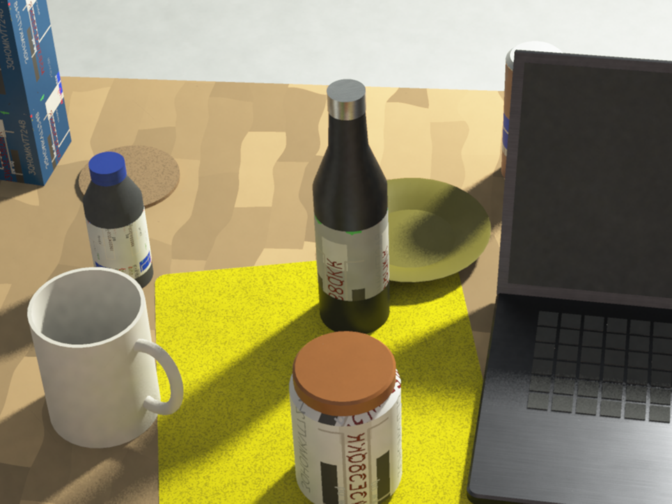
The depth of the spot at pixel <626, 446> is 125.5 cm.
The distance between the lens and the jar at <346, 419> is 116.3 cm.
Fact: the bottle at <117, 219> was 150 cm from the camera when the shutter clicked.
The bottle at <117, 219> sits 150 cm from the camera.
